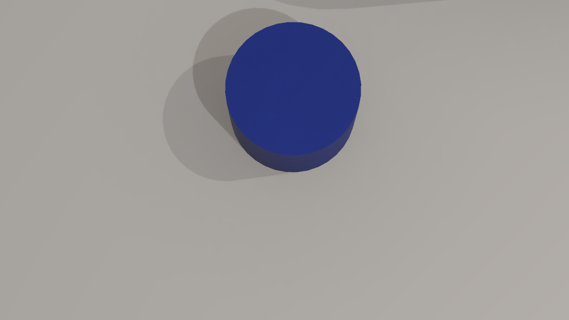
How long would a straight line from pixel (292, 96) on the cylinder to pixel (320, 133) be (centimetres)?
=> 1.1 cm
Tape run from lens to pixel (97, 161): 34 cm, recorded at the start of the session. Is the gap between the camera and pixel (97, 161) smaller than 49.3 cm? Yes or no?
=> yes
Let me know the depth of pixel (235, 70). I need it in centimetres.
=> 31.5 cm
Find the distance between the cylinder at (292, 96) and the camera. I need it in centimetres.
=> 31.4 cm
